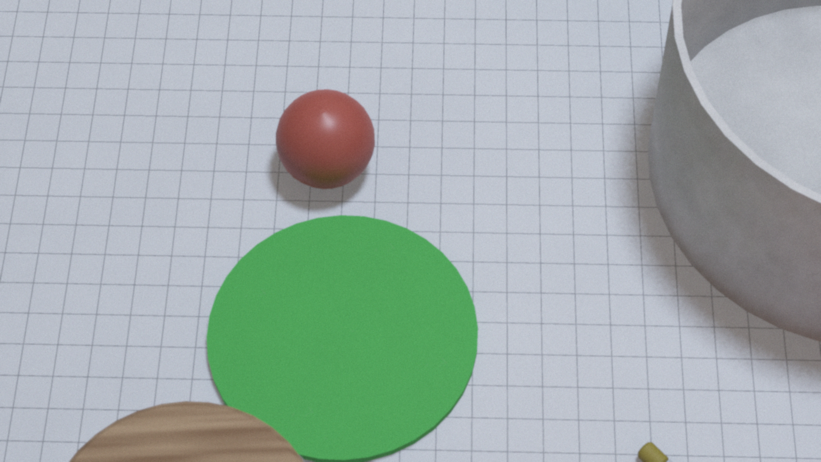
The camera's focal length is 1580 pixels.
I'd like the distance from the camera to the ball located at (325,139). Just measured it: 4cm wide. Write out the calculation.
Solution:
Actual size = 4.0 cm, as given
Edge pixels: (290, 104), (360, 174)
Size in pixels = √((360 - 290)² + (174 - 104)²) = 99 px
Distance = focal length × actual size / size in pixels = 1580 × 4.0 / 99 = 63.8 cm
